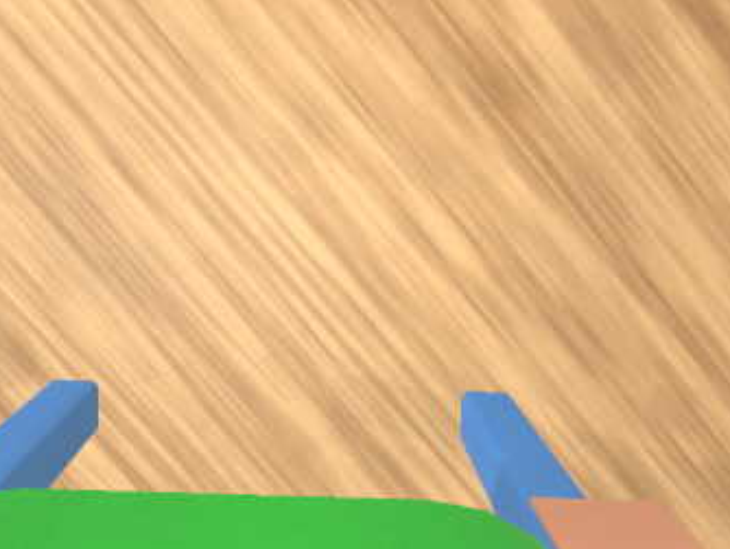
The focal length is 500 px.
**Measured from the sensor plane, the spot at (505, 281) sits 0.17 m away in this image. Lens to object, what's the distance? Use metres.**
The z-distance from the camera to the spot at (505, 281) is 0.17 m.

